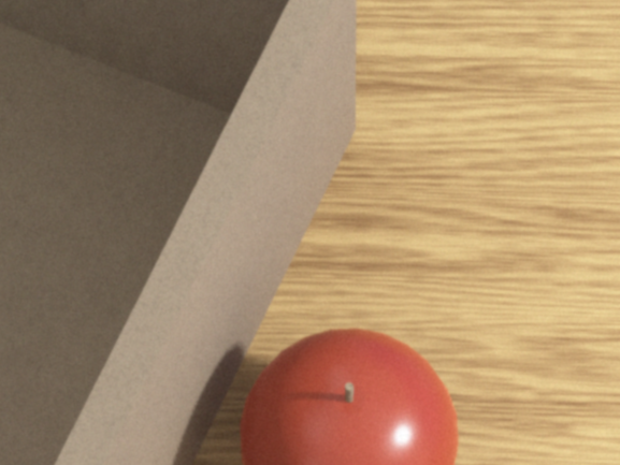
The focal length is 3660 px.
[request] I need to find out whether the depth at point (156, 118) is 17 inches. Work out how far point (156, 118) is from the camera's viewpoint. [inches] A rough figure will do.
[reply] 49
